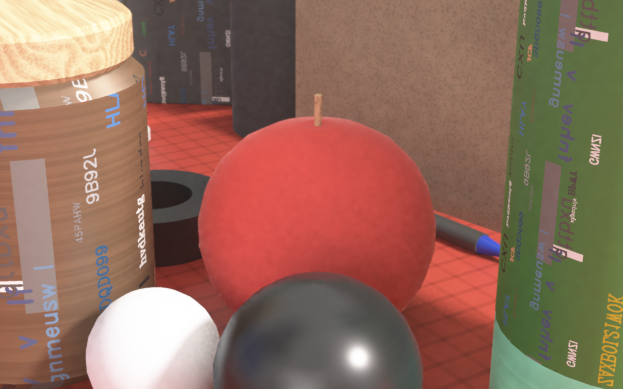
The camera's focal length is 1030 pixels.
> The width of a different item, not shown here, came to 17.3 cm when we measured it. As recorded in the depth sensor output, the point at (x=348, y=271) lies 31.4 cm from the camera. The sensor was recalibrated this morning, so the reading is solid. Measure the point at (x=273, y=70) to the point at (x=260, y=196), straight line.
Straight line: 22.5 cm.
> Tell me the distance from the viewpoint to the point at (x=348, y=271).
That's given as 31.4 cm.
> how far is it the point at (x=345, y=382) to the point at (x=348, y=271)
It comes to 6.7 cm.
